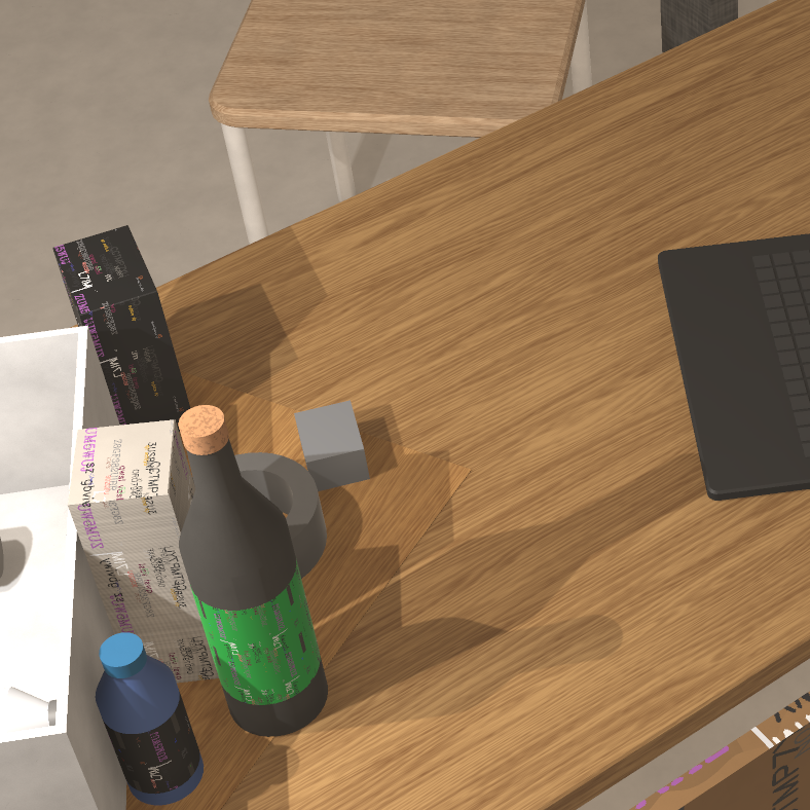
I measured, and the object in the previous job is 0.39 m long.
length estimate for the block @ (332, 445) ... 0.07 m.
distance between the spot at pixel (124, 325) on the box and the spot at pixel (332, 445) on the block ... 0.19 m.
